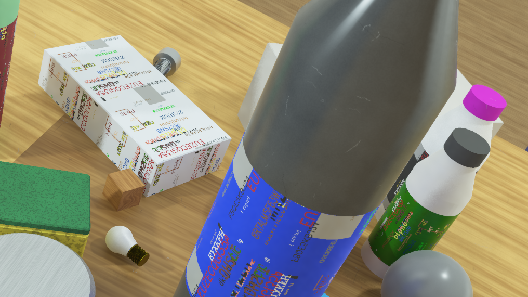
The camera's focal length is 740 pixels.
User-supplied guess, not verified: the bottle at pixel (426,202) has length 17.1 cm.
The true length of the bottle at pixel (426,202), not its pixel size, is 13.9 cm.
